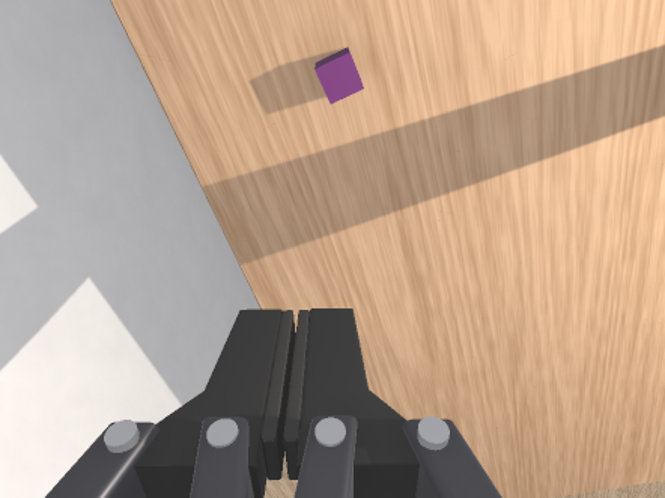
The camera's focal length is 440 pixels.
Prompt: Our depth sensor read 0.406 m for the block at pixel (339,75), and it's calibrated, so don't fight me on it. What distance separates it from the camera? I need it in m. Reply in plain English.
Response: The range from the camera to the block at pixel (339,75) is 0.406 m.

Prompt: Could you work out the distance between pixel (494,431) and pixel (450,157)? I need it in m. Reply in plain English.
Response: Pixel (494,431) and pixel (450,157) are 0.514 m apart.

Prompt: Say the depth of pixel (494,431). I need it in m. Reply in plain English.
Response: Seen from the camera, pixel (494,431) lies at a depth of 0.753 m.

